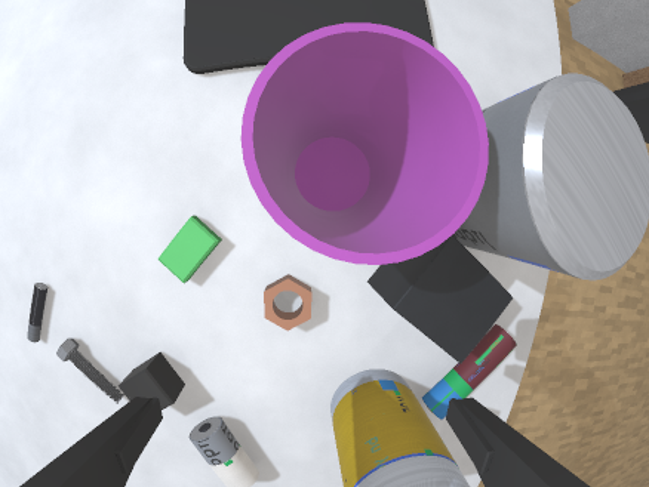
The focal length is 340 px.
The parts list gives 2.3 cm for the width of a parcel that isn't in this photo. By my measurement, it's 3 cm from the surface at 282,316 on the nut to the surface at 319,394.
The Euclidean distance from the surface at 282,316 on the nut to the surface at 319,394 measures 3 cm.
